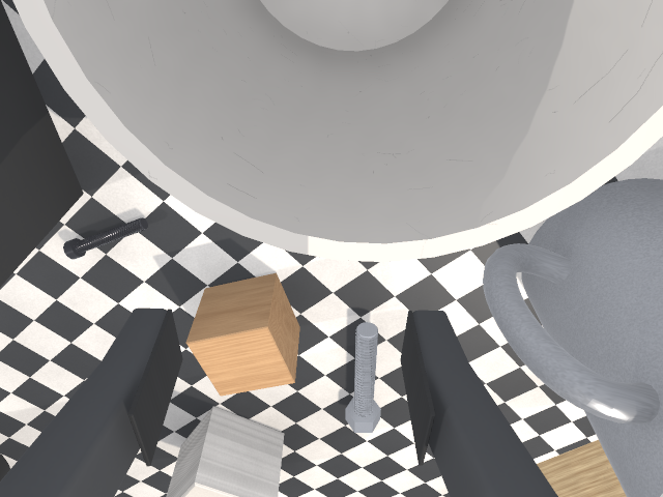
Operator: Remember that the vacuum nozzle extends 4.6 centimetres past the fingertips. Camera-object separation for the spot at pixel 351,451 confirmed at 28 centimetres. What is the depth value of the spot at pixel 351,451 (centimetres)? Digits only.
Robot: 28
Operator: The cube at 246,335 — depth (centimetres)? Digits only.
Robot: 18
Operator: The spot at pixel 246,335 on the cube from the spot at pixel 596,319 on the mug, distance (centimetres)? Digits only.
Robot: 11.8
